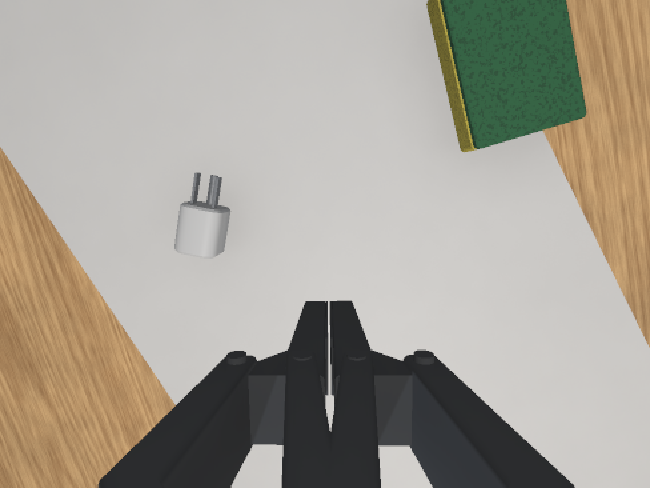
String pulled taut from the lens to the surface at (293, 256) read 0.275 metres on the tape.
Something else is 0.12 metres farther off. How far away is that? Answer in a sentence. That comes to 0.395 metres.
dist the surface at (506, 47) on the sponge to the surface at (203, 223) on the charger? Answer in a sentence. The direct distance between the surface at (506, 47) on the sponge and the surface at (203, 223) on the charger works out to 0.207 metres.
